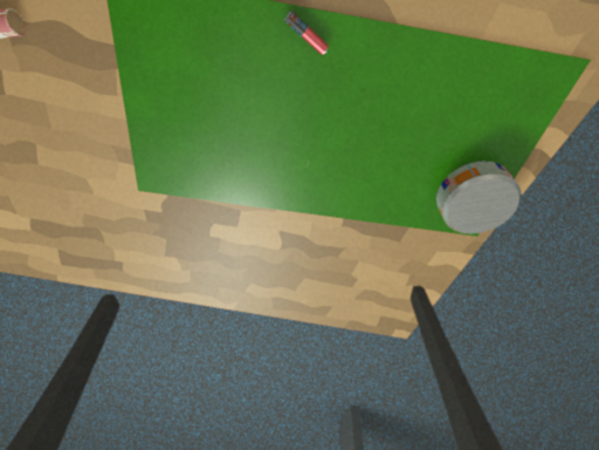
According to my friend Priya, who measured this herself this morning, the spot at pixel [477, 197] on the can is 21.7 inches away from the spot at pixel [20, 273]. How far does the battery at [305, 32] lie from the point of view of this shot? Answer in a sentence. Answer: The camera is separated from the battery at [305, 32] by 10.6 inches.
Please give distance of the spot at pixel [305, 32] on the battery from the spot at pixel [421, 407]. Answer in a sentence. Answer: Taking depth into account, the spot at pixel [305, 32] on the battery and the spot at pixel [421, 407] are 83.9 inches apart.
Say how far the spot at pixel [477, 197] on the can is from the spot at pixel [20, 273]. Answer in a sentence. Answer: The straight-line distance between the spot at pixel [477, 197] on the can and the spot at pixel [20, 273] is 21.7 inches.
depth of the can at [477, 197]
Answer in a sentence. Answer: Seen from the camera, the can at [477, 197] lies at a depth of 13.3 inches.
